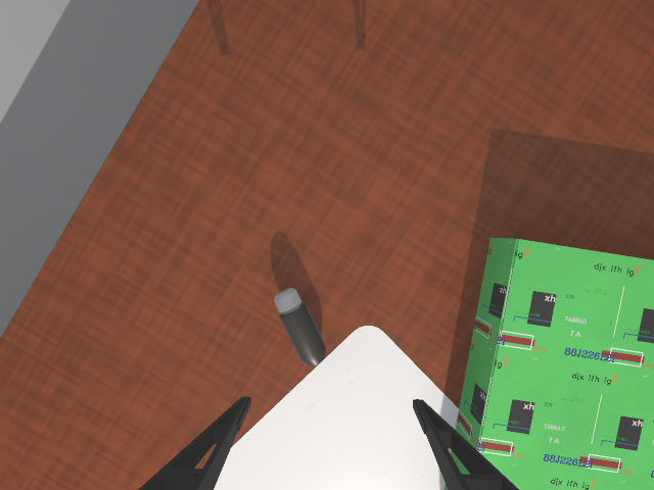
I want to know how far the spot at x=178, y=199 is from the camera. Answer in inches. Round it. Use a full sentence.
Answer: The spot at x=178, y=199 is at a depth of 8 inches.
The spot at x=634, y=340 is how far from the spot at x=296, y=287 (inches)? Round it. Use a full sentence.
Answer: The 3D distance between the spot at x=296, y=287 and the spot at x=634, y=340 comes to 8 inches.
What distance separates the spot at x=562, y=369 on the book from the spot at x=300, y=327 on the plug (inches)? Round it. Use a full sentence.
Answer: Measured in 3D, the distance from the spot at x=562, y=369 on the book to the spot at x=300, y=327 on the plug is 6 inches.
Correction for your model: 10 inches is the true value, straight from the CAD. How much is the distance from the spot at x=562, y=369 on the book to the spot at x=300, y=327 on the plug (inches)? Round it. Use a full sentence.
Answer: The direct distance between the spot at x=562, y=369 on the book and the spot at x=300, y=327 on the plug works out to 10 inches.
